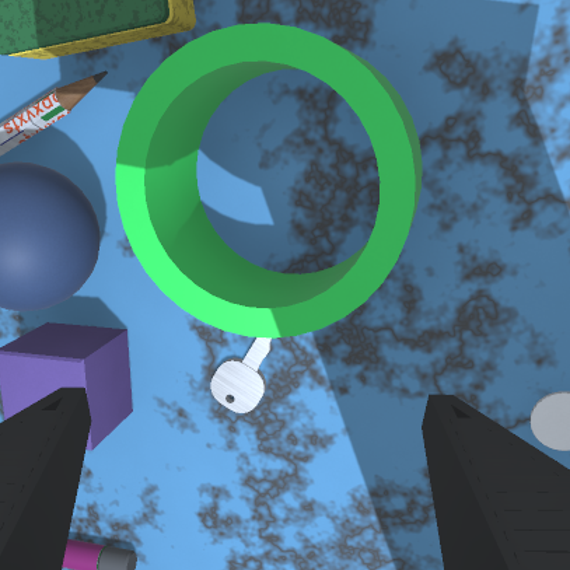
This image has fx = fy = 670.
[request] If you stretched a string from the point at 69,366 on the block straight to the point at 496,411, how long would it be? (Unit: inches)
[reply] 6.5 in
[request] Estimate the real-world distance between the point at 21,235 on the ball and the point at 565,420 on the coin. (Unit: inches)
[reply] 8.2 in
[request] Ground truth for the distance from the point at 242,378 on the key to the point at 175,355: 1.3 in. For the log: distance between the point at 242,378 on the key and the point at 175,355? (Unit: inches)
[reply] 1.3 in
